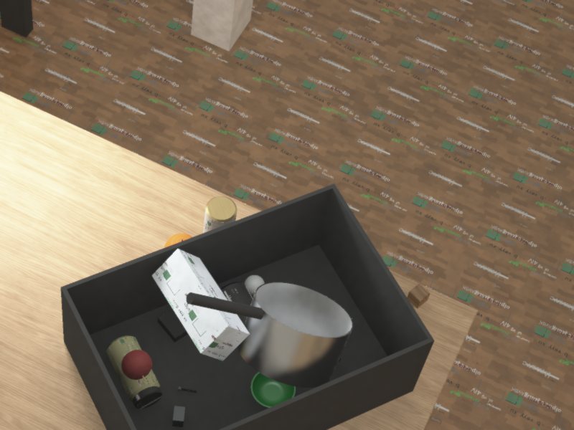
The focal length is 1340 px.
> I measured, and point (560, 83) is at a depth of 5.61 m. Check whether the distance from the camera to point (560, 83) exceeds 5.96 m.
no
